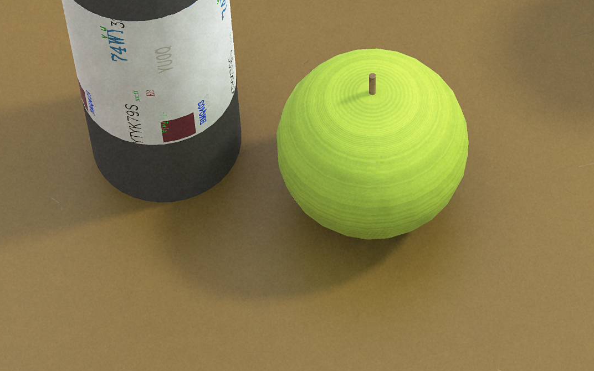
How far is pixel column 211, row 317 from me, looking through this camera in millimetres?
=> around 754mm
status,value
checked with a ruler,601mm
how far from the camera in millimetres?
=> 601mm
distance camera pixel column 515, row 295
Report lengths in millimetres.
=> around 602mm
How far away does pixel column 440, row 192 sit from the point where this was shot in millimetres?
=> around 586mm
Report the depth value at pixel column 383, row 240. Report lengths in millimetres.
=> around 614mm
